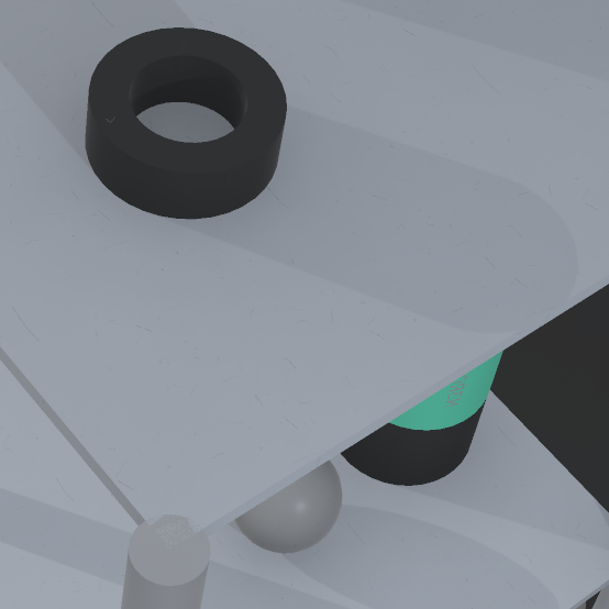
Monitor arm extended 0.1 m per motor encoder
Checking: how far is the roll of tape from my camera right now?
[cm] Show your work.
Real span ≈ 5.2 cm
Opposite edges: (88, 107), (281, 139)
Span in the image = √((281 - 88)² + (139 - 107)²) = 196 px
Focal length ≈ 2050 px
Distance = focal length × real span / span in the image = 2050 × 5.2 / 196 = 54.4 cm
